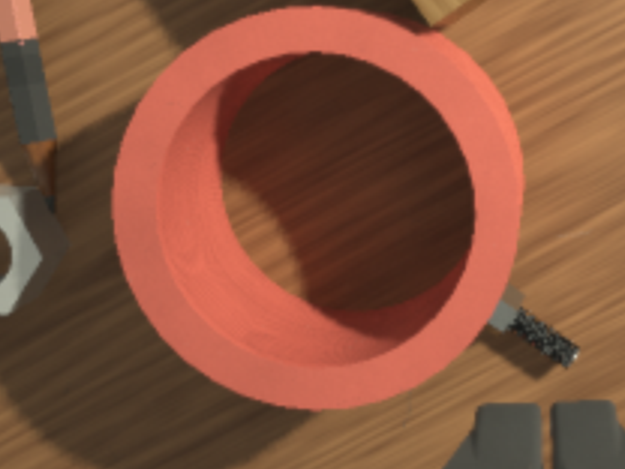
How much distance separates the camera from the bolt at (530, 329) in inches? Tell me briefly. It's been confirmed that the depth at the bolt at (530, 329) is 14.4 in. Depth: 14.4 in.
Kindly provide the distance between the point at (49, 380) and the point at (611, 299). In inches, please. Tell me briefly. Straight line: 8.5 in.
